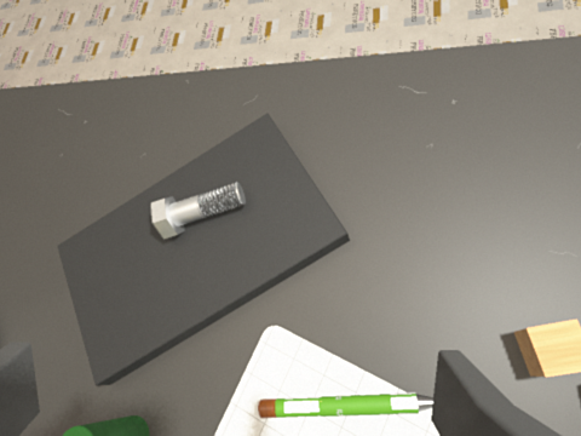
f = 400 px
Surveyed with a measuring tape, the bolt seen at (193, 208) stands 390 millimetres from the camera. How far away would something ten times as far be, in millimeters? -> 3900 millimetres
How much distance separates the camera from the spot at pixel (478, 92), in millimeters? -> Approx. 424 millimetres
